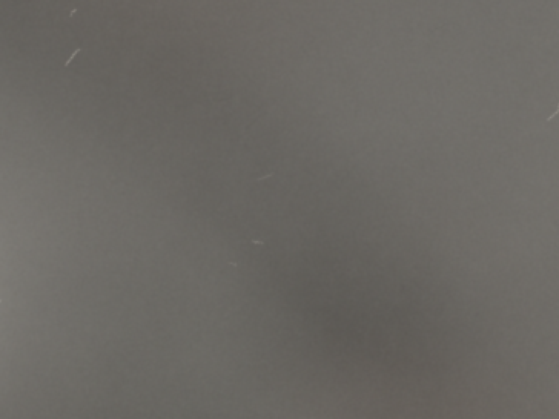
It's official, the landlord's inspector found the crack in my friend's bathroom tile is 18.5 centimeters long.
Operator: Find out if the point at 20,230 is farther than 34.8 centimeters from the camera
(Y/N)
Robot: N.
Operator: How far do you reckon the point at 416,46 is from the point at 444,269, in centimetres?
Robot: 7 centimeters.
